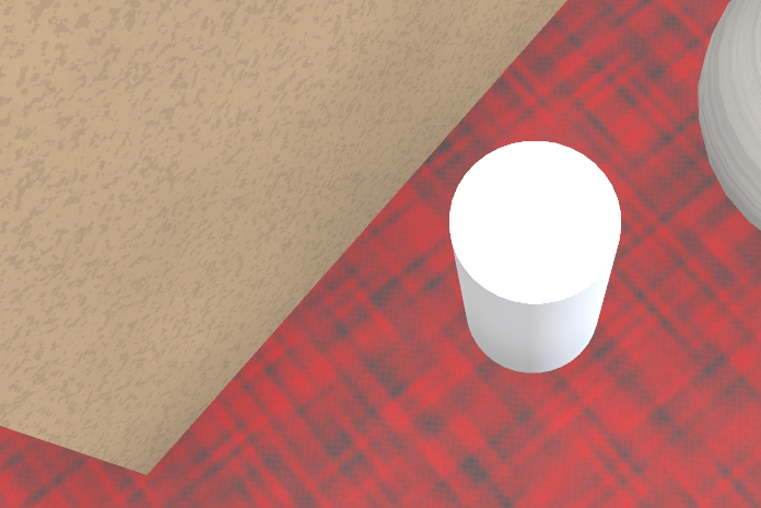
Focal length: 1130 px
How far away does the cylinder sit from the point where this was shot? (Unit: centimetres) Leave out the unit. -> 20.3
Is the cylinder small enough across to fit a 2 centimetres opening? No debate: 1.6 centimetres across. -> yes
